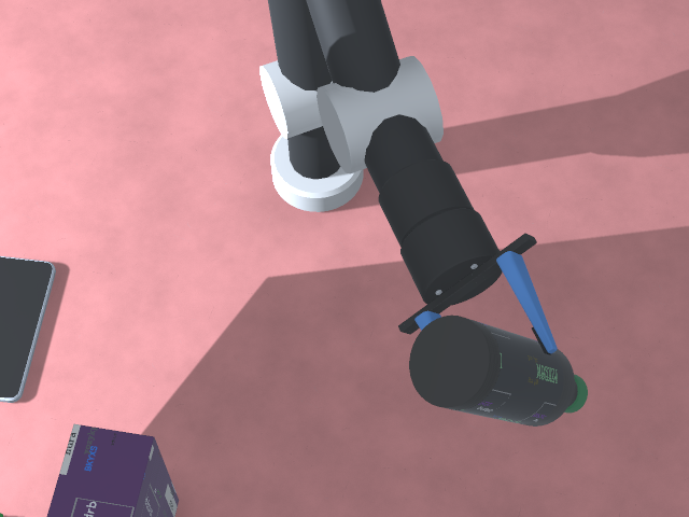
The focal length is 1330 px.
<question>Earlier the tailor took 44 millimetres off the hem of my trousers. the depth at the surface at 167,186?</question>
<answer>Close to 1387 millimetres.</answer>
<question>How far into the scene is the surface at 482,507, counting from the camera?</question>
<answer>Roughly 1214 millimetres.</answer>
